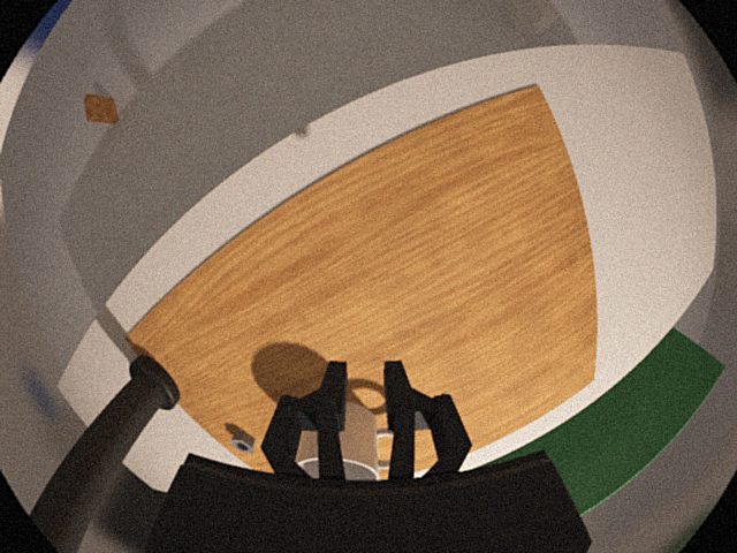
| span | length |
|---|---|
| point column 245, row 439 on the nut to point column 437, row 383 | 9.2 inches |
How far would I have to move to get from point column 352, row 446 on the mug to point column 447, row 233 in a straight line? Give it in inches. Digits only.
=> 7.2
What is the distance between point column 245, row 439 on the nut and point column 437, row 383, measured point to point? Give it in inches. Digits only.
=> 9.2
